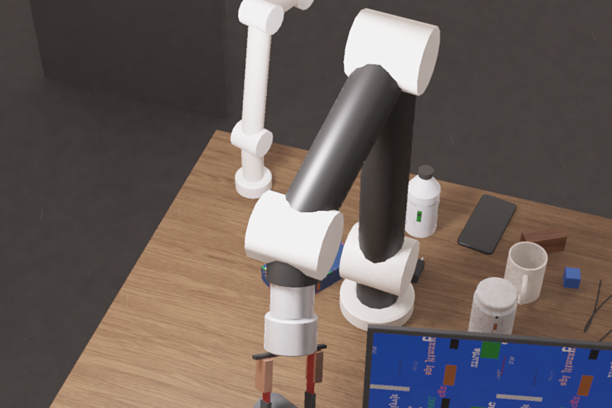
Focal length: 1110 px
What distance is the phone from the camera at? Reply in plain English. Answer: 7.4 feet.
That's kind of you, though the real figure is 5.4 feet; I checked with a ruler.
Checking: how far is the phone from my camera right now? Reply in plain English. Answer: Based on your figure, 5.4 feet.
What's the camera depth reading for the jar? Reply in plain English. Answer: That's 4.6 feet.
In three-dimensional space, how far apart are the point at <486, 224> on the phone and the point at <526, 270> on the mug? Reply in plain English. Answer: Straight line: 0.5 feet.
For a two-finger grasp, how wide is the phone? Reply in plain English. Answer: 0.2 feet
